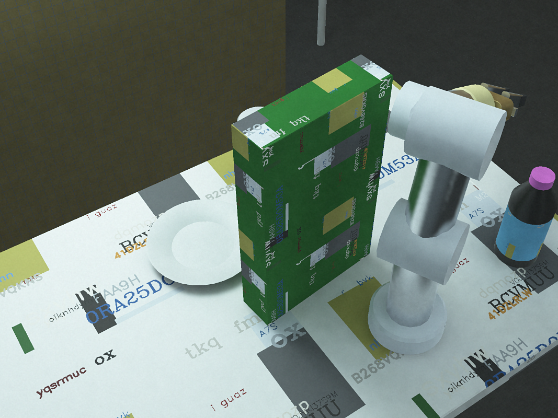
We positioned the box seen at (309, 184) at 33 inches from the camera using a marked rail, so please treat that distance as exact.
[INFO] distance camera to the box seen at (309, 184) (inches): 33
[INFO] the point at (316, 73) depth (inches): 103
